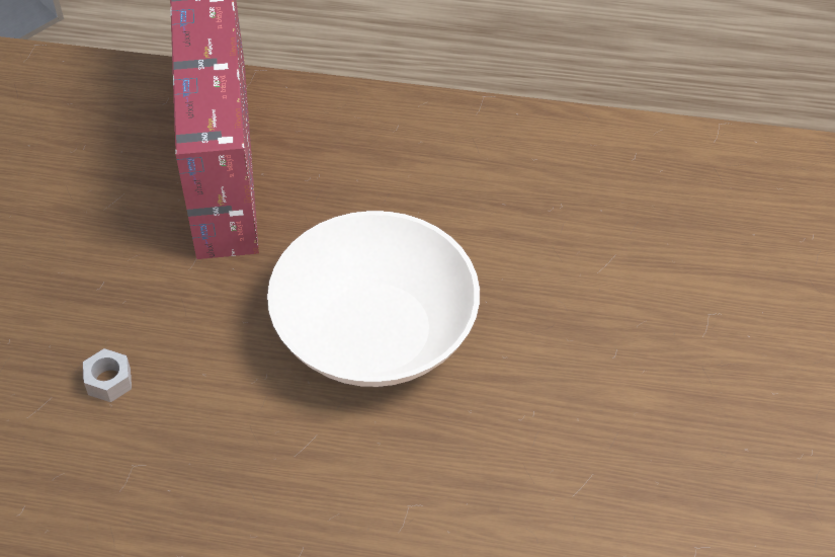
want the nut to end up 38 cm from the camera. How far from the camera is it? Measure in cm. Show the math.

True size ≈ 2.6 cm
Edge pixels: (84, 377), (130, 373)
Apparent size = √((130 − 84)² + (377 − 373)²) = 46 px
Focal length ≈ 1410 px
Depth = focal length × true size / apparent size = 1410 × 2.6 / 46 = 79.7 cm
